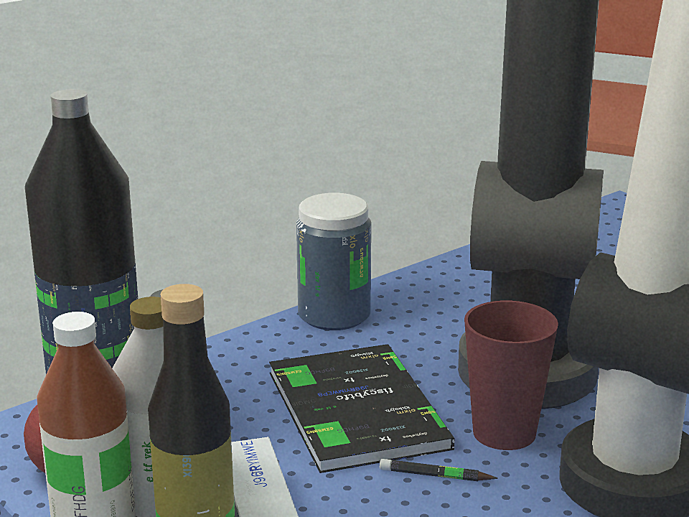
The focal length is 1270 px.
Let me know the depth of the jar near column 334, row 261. About 1302 mm
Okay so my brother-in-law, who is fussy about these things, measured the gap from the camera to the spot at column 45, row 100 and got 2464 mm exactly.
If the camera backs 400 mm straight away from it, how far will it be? 2864 mm
